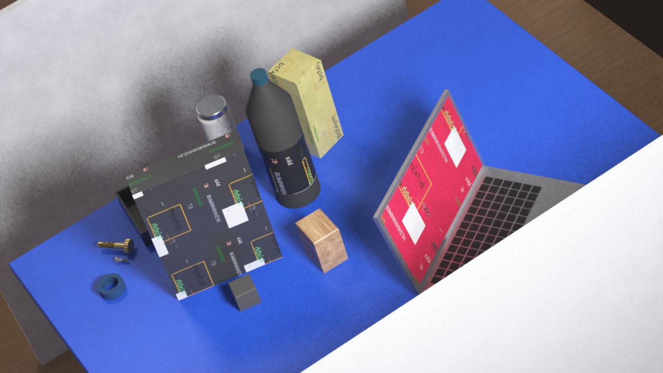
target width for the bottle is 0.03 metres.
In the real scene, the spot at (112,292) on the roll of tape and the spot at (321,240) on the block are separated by 0.41 metres, point to point.
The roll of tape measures 0.05 metres across.
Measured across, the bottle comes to 0.09 metres.
